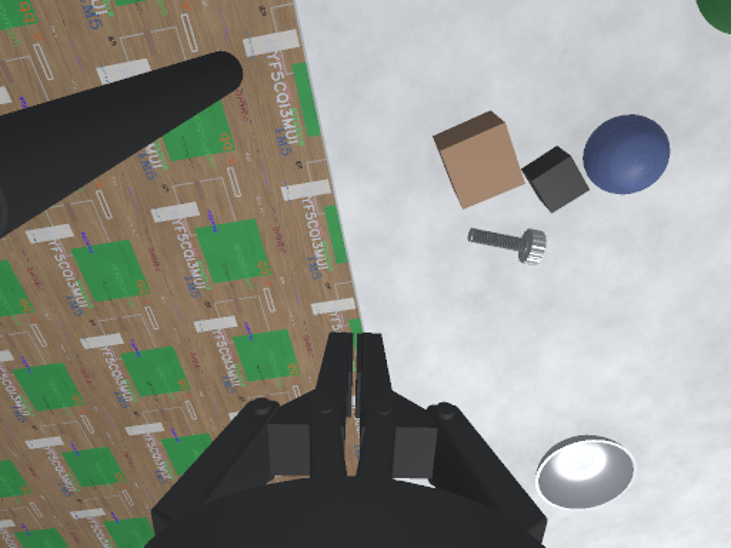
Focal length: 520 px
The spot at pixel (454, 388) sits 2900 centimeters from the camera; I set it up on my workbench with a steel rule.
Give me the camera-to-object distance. I think there's been a mix-up: it looks like 51.4 centimeters, not 2900 centimeters.
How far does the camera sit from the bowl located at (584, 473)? That's 56.1 centimeters.
